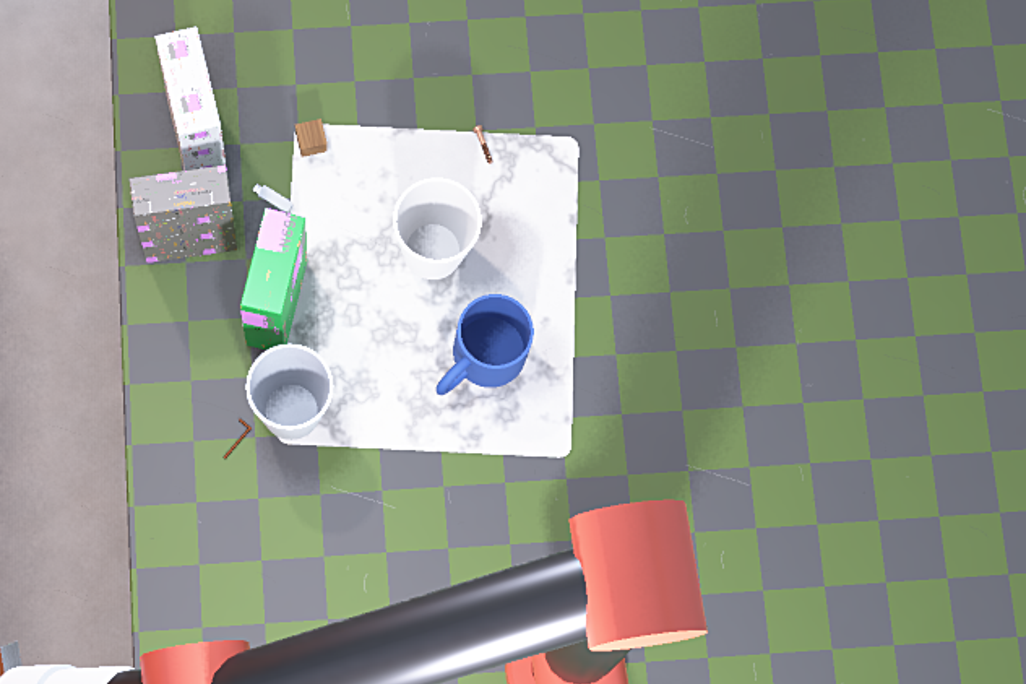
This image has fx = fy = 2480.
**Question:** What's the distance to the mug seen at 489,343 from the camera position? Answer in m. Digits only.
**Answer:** 2.31

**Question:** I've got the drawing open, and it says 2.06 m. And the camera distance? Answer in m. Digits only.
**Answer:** 2.06

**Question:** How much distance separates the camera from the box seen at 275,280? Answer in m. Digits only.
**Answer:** 1.93

